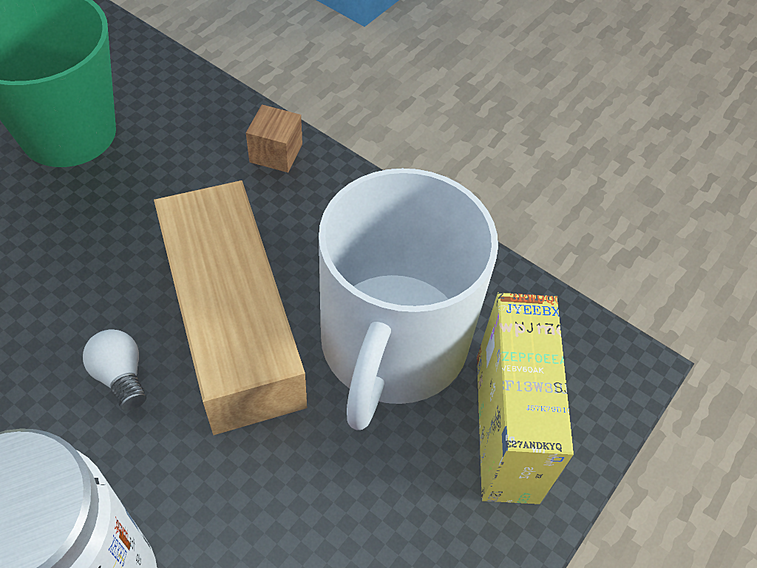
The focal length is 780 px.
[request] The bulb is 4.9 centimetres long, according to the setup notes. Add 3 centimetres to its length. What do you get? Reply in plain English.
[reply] It works out to 7.9 centimetres.
